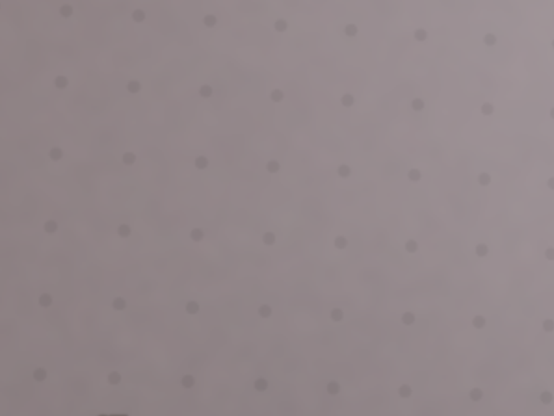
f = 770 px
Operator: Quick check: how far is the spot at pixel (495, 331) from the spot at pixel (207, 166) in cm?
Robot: ~8.3 cm.
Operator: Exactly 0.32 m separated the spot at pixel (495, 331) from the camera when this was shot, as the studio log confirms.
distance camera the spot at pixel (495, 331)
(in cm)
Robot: 32 cm.
